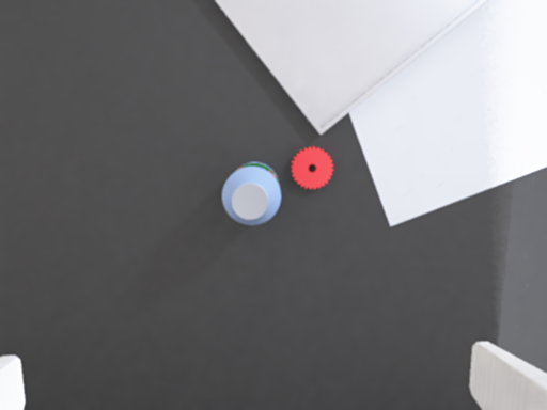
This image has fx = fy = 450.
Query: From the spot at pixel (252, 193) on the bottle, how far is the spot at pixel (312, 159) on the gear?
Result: 116 millimetres
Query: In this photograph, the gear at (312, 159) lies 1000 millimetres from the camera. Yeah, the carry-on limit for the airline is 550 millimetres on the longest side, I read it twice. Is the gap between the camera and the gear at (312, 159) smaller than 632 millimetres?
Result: no
